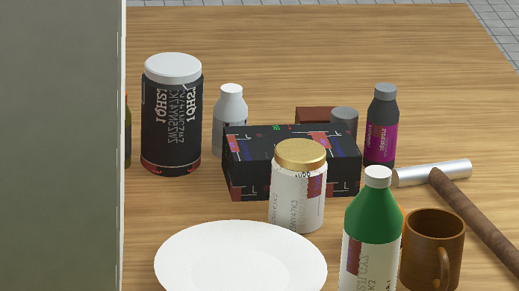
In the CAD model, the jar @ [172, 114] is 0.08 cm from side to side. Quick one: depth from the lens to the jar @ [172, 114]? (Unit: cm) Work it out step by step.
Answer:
0.08 cm can't be right, so I'll go by the picture.
Actual size ≈ 8.0 cm
Opposite edges: (141, 113), (201, 115)
Size in pixels = sqrt((201 - 141)^2 + (115 - 113)^2) = 60 px
Focal length ≈ 1370 px
Depth = focal length * actual size / size in pixels = 1370 * 8.0 / 60 = 182.7 cm
